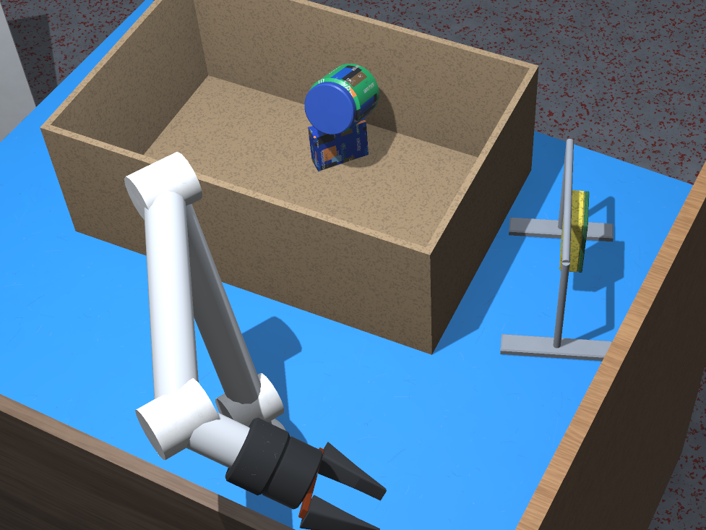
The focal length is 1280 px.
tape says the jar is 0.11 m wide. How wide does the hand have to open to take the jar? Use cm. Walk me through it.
Real span = 11.0 cm (from the question)
No estimate is needed, so the answer is 11.0 cm.
